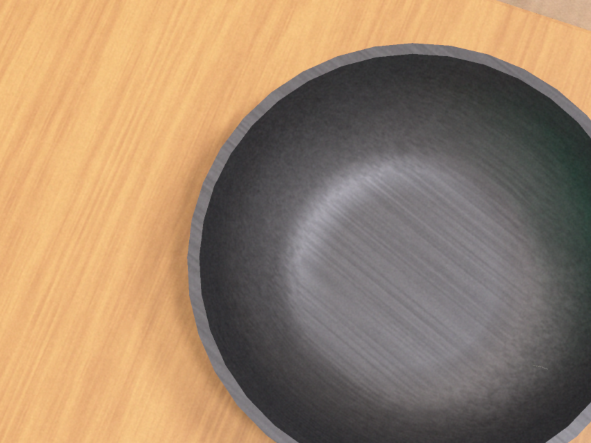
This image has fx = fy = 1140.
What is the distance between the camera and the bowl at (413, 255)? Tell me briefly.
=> Approximately 0.307 m.
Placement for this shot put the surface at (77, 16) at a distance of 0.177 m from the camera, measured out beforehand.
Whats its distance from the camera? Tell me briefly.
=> Depth: 0.177 m.
